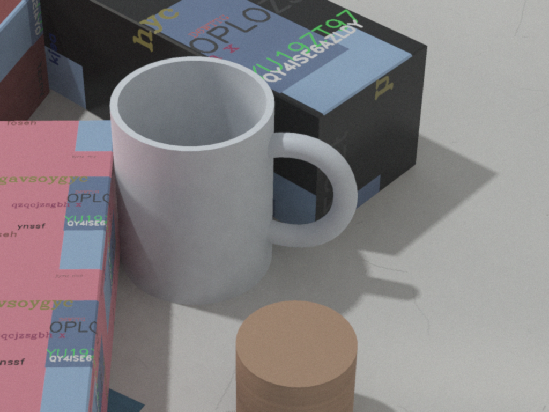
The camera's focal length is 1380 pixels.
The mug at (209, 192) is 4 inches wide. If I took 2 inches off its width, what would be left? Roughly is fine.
2 inches

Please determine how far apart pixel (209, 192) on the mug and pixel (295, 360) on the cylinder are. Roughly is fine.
3 inches

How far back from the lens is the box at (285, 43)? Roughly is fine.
25 inches

